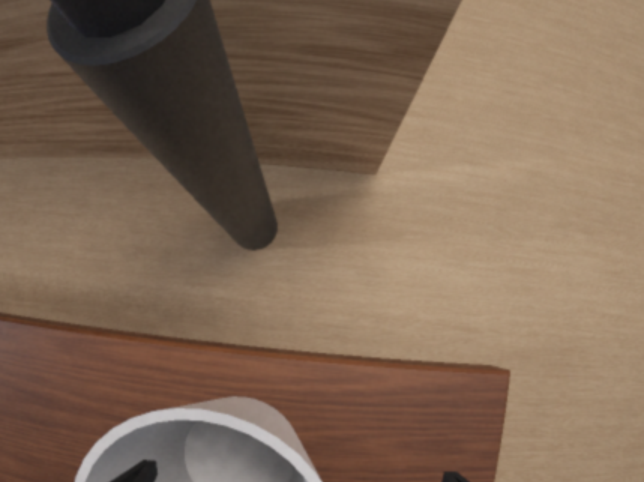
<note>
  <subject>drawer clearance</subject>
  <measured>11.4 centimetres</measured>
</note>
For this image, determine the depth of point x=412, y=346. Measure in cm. I'd say 83.3 centimetres.
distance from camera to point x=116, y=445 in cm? Roughly 11.1 centimetres.
